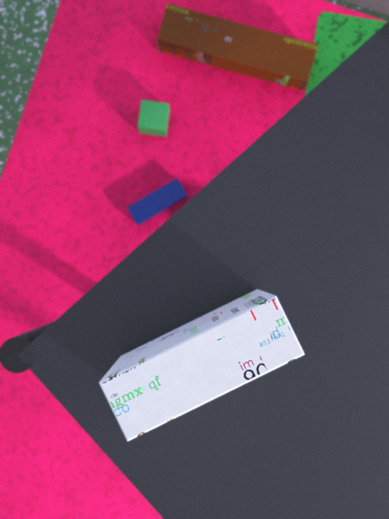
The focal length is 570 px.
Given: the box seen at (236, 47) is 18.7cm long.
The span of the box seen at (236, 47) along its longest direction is 18.7cm.
